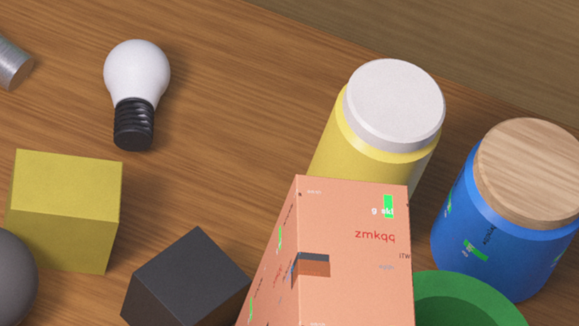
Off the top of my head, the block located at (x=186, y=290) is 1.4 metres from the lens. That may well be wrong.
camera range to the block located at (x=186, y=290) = 1.29 metres
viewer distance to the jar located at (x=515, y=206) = 1.31 metres
